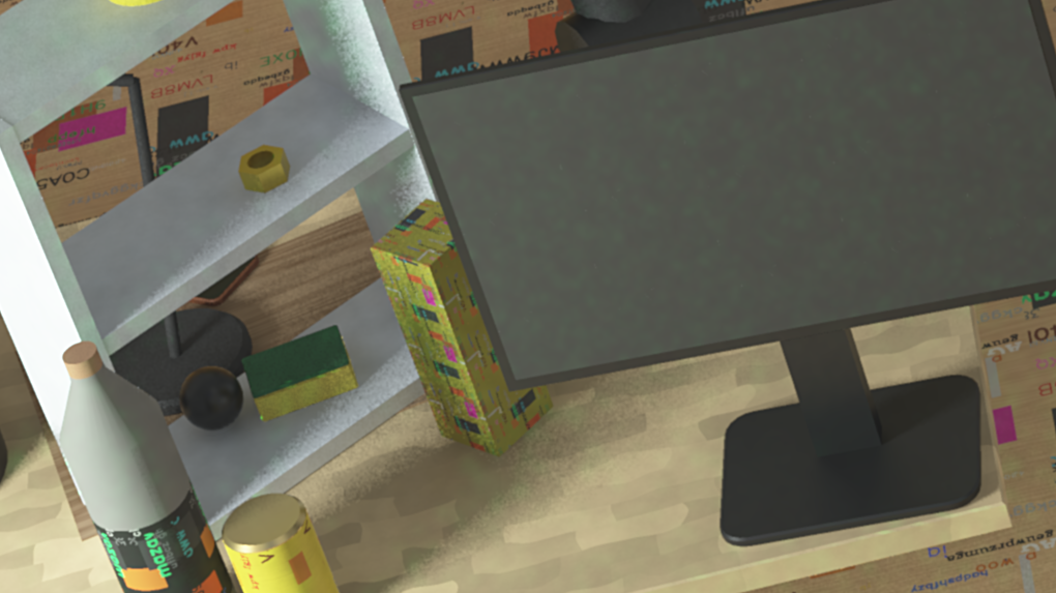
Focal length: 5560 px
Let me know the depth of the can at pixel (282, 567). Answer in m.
4.61 m or so.
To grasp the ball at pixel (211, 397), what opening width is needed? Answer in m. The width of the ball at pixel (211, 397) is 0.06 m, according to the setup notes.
It's 0.06 m.
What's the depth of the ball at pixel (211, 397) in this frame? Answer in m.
5.27 m from the camera.
